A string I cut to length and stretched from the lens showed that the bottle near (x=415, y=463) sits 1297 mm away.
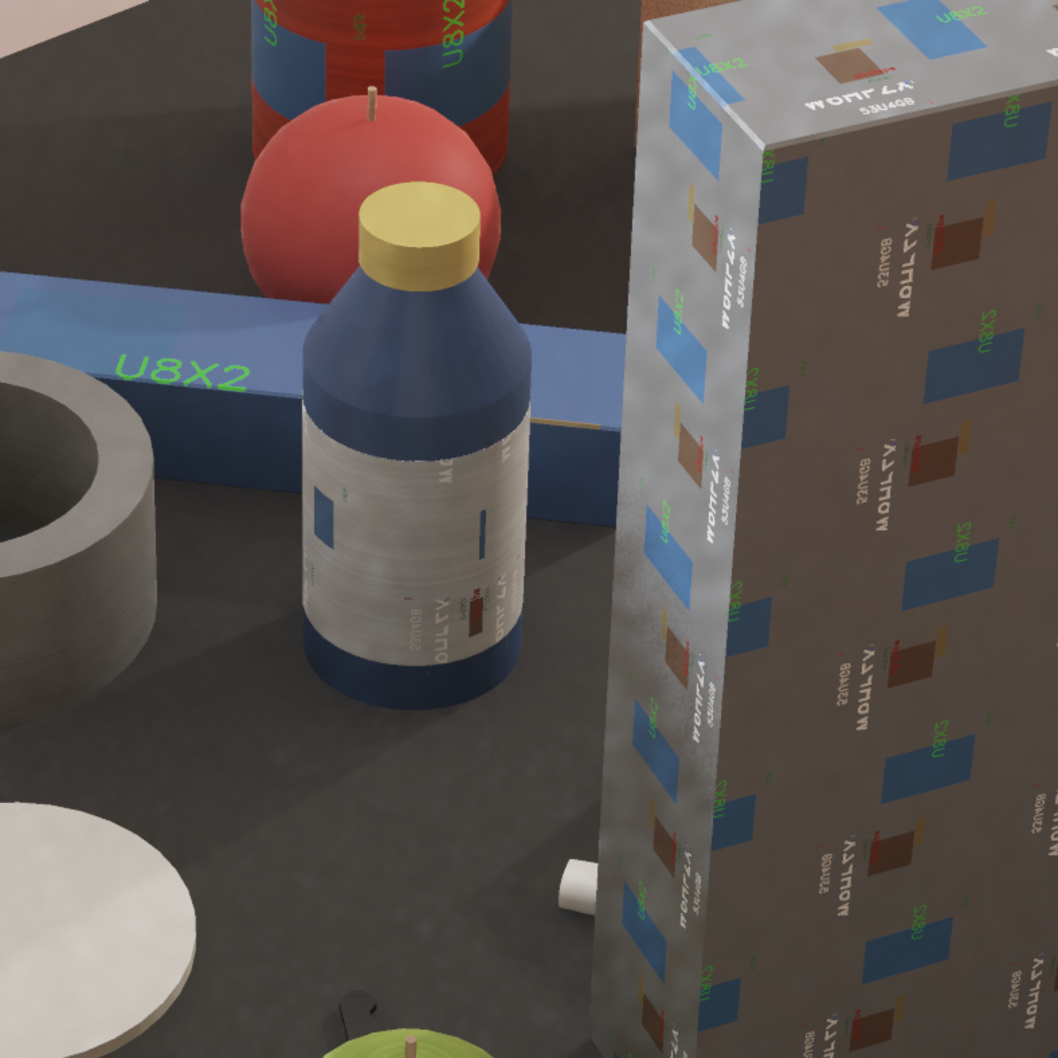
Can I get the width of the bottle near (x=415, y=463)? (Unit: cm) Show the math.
Distance from the camera = 129.7 cm (given)
Edges: (302, 446), (528, 446)
Apparent size = 528 - 302 = 226 px
Focal length ~ 4280 px
Physical size = distance from the camera * apparent size / focal length = 129.7 * 226 / 4280 = 6.8 cm
